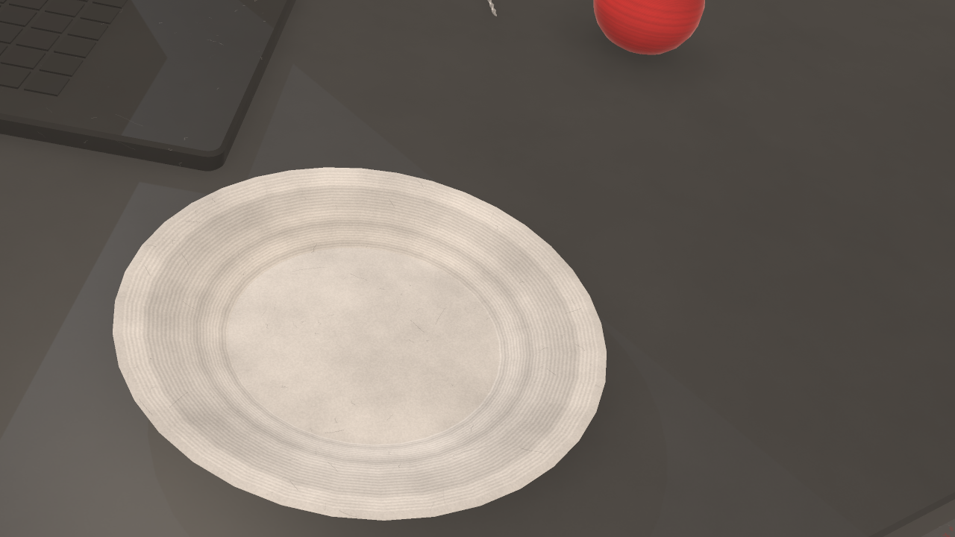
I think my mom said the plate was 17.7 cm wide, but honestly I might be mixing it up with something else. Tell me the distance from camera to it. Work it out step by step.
Physical size: about 19.3 cm
Edge pixels: (113, 324), (606, 362)
Size in the image = sqrt((606 - 113)^2 + (362 - 324)^2) = 494 px
Focal length: about 990 px
Distance = focal length * physical size / size in the image = 990 * 19.3 / 494 = 38.7 cm
